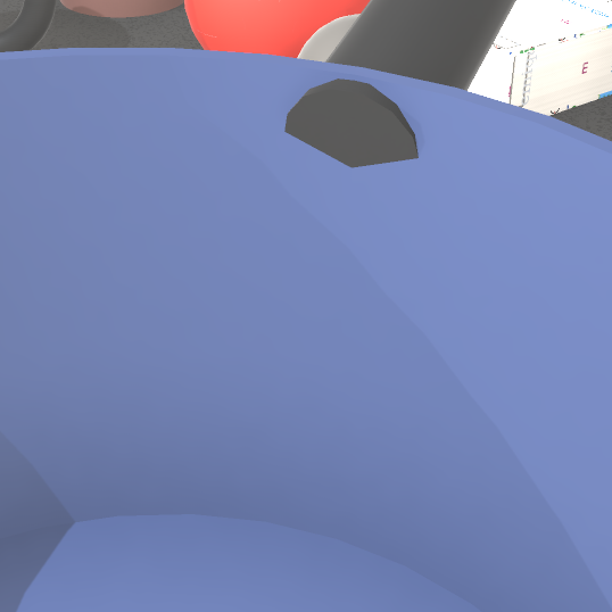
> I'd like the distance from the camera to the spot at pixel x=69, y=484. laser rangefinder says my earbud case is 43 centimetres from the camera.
21 centimetres
